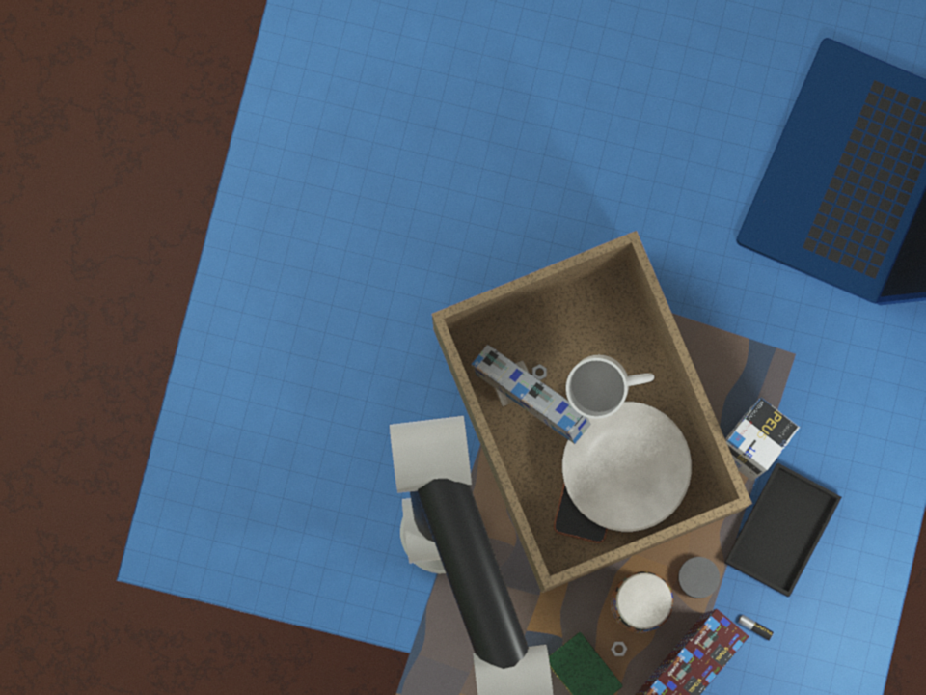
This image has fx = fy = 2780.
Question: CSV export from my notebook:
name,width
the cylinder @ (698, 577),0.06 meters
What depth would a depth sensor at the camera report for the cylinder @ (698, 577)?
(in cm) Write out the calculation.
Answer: Actual span ~ 6.0 cm (given)
Edges: (678, 577), (719, 577)
Apparent span = 719 - 678 = 41 px
Depth = focal length * actual span / apparent span = 2780 * 6.0 / 41 = 406.8 cm
